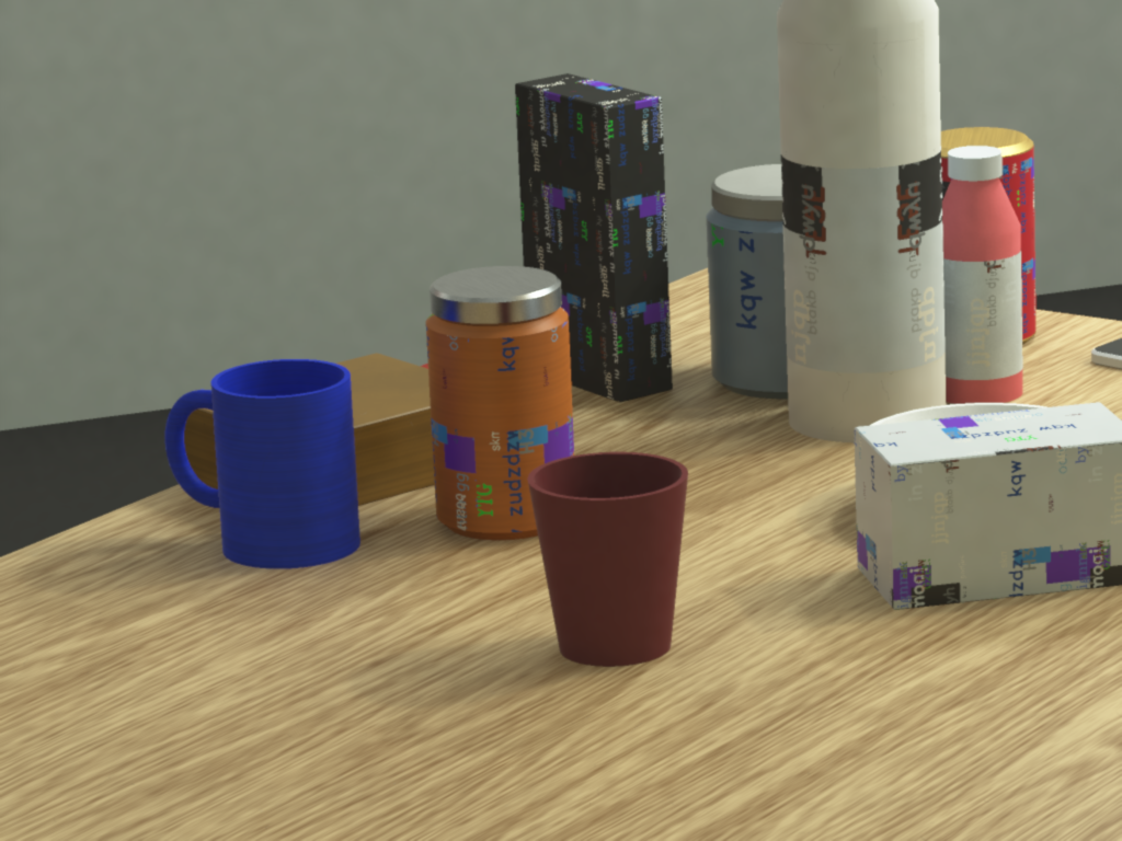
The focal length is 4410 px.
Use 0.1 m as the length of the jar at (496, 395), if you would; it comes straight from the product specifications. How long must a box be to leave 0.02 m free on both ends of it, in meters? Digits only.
0.14
